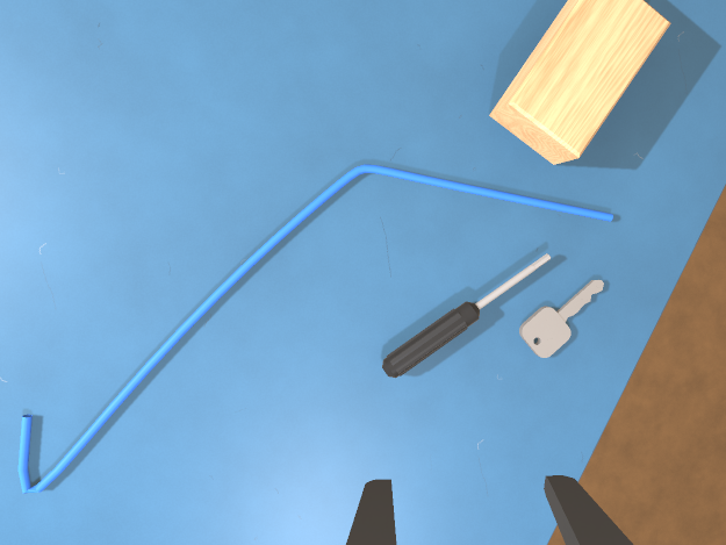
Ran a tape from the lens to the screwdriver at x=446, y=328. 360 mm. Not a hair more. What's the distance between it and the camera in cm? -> 36 cm.
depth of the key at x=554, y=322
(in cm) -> 38 cm.
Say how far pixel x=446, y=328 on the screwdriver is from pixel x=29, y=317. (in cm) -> 27.4 cm.
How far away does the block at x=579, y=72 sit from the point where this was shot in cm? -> 33.3 cm.
